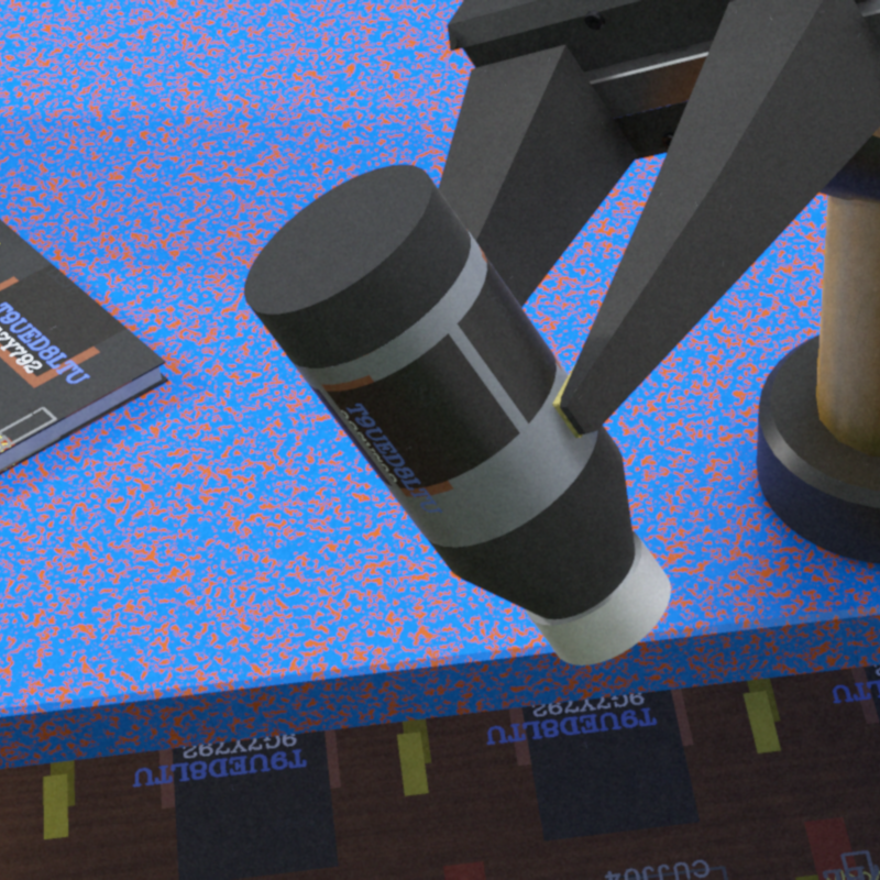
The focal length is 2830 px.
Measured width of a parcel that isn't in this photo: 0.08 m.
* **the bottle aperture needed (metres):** 0.04
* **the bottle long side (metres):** 0.12
